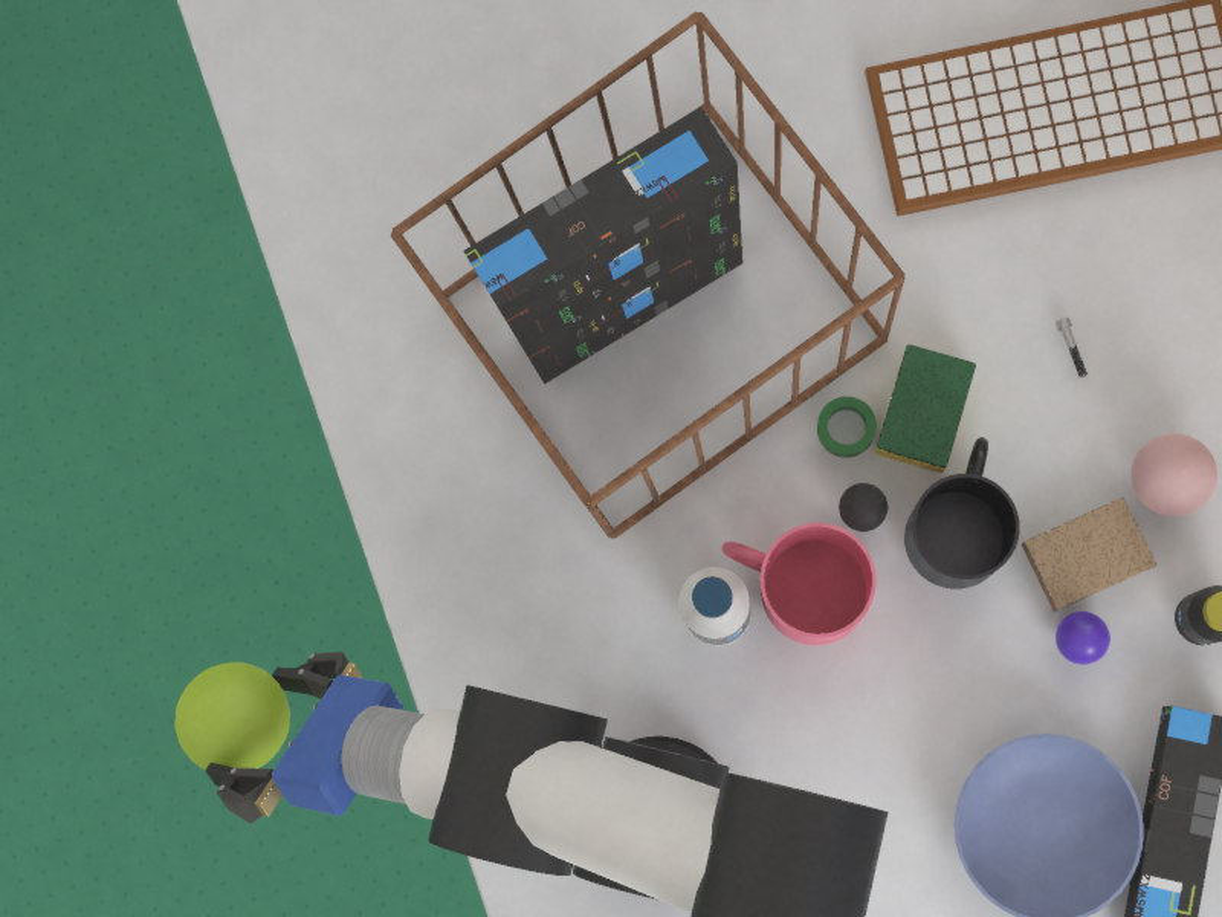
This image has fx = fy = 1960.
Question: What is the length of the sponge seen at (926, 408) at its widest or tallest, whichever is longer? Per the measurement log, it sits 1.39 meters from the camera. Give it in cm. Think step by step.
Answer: Distance from the camera = 139.0 cm, as given
Edge pixels: (909, 464), (941, 354)
Apparent span = sqrt((941 - 909)**2 + (464 - 354)**2) = 115 px
True span = distance from the camera * apparent span / focal length = 139.0 * 115 / 1960 = 8.2 cm
